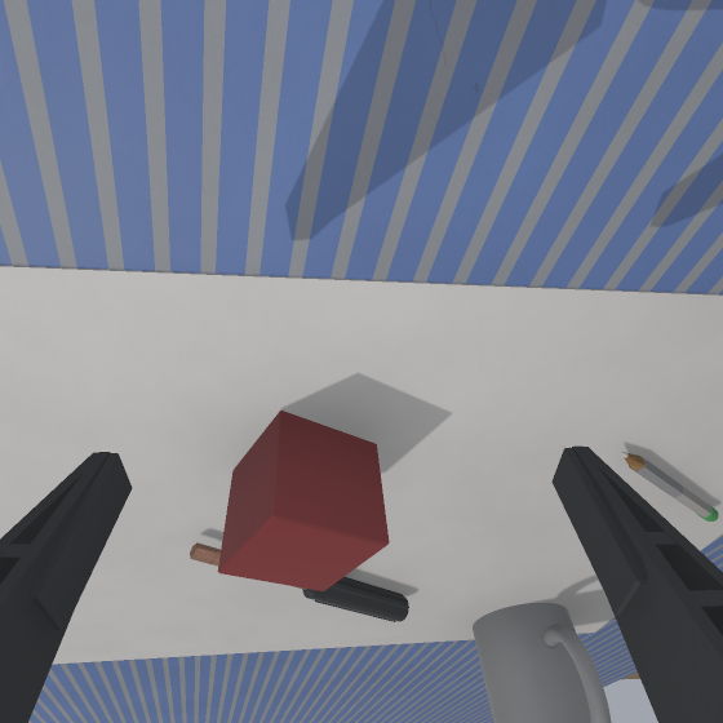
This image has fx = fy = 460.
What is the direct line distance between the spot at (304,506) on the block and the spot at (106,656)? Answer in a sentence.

It's about 296 millimeters.

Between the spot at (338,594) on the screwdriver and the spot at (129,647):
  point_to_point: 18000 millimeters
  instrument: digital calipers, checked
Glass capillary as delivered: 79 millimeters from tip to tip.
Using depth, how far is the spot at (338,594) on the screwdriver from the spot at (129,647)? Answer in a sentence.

18000 millimeters can't be right. It looks like about 176 millimeters.

